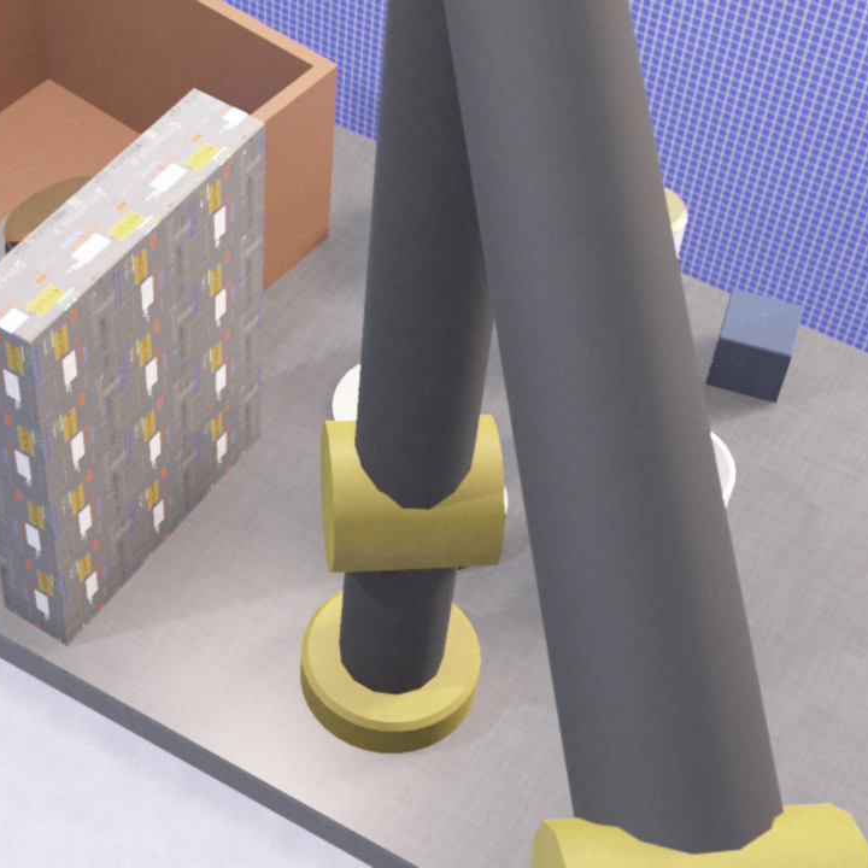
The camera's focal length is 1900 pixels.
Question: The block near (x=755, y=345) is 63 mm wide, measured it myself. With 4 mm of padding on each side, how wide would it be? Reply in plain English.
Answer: Going by the figure you gave, it's 71 mm.

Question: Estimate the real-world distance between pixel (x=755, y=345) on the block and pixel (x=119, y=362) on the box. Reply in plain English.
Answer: The segment joining pixel (x=755, y=345) on the block and pixel (x=119, y=362) on the box has a length of 593 mm.

